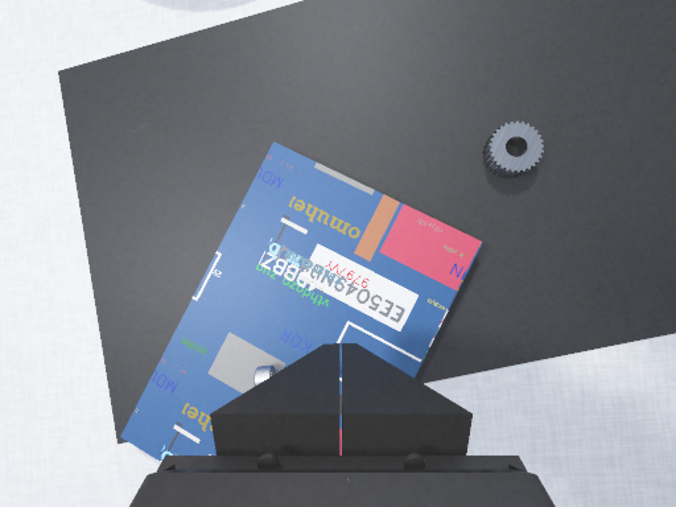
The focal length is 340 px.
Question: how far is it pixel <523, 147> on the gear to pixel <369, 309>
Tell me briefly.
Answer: Close to 12 centimeters.

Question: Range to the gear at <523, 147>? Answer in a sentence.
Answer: It's about 18.3 centimeters away.

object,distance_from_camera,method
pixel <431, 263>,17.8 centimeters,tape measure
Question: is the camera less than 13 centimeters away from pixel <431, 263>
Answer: No.

